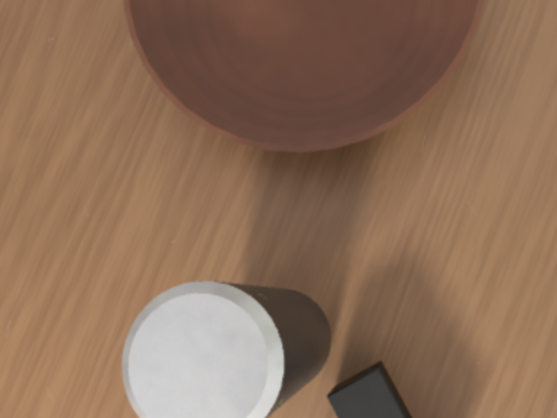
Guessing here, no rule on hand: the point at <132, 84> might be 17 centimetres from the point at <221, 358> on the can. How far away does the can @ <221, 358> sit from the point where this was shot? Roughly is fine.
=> 19 centimetres
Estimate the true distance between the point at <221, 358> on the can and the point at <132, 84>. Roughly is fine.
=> 22 centimetres
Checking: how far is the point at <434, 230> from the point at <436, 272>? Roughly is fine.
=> 2 centimetres
